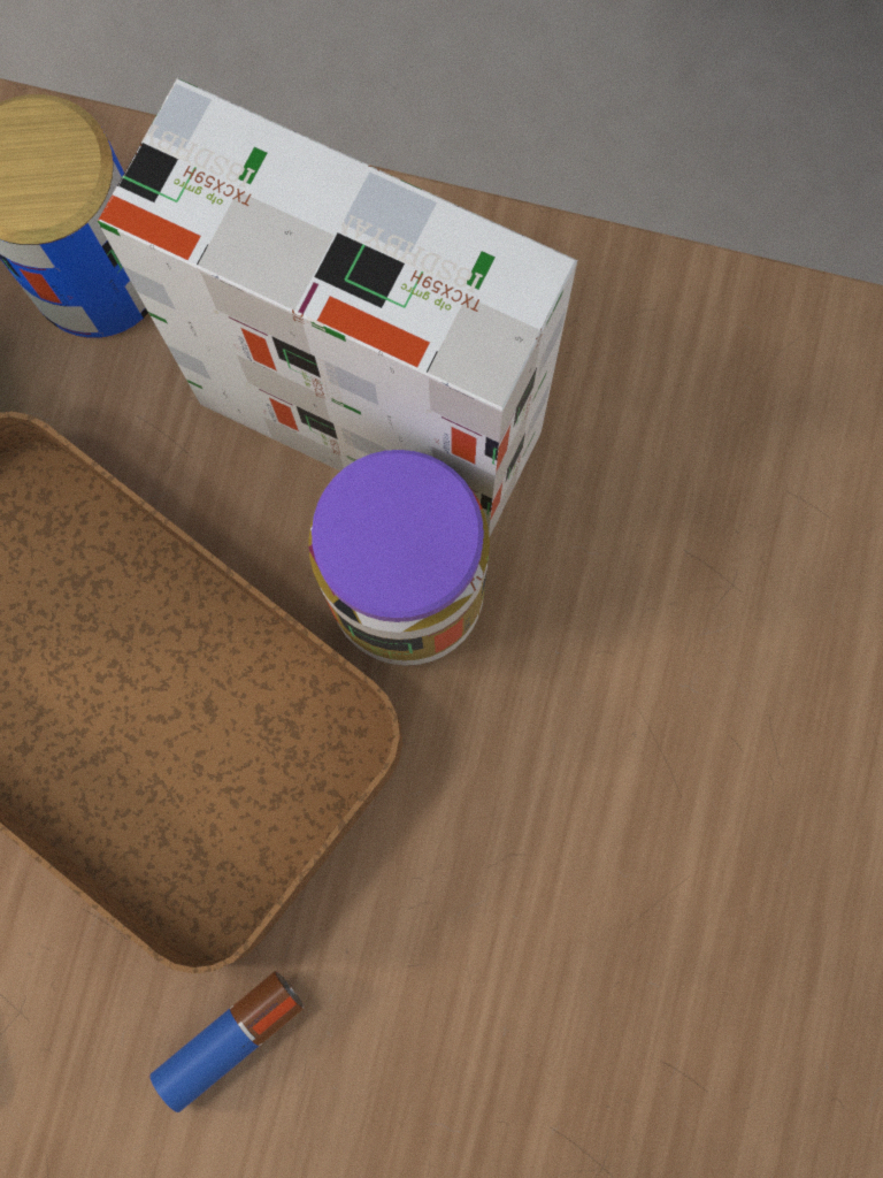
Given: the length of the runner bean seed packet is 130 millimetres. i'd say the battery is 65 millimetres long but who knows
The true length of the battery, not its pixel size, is 72 millimetres.
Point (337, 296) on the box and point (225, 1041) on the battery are 334 millimetres apart.
